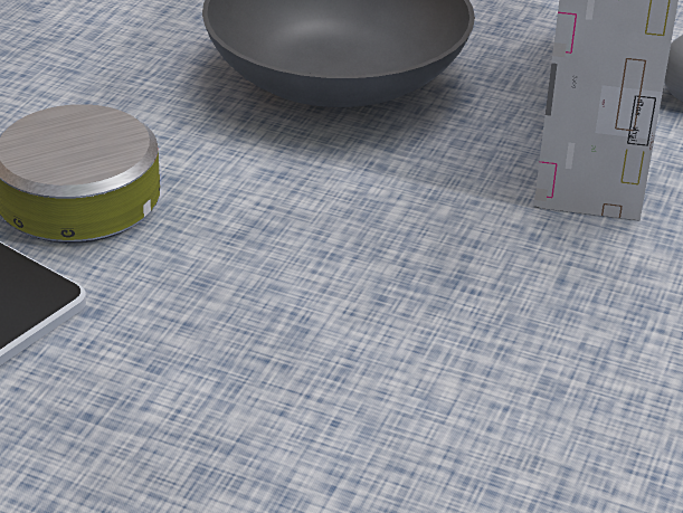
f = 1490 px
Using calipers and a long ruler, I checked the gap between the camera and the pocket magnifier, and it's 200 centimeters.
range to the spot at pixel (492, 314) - 70.6 centimeters
